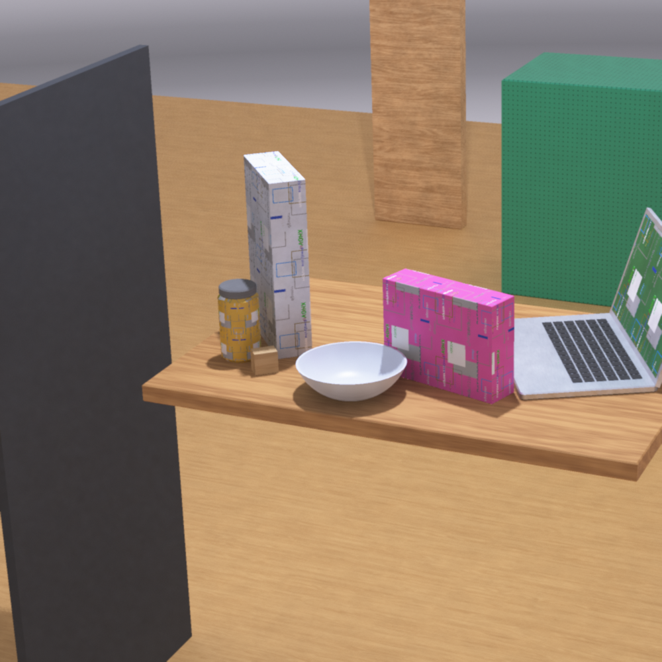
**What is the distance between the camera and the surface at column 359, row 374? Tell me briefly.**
Approximately 9.2 feet.

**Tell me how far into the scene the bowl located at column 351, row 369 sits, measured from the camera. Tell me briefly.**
9.2 feet.

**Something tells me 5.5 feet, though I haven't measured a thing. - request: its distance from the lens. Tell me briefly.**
Looks like 9.2 feet.

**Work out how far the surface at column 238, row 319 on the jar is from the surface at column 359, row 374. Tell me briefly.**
Straight line: 0.7 feet.

